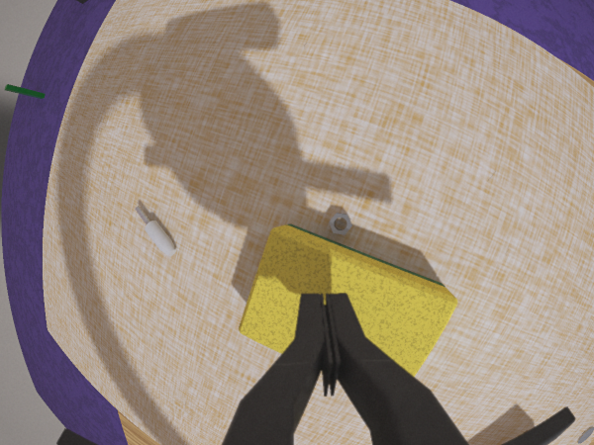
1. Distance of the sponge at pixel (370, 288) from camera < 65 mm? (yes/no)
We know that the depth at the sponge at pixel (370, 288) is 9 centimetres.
No.
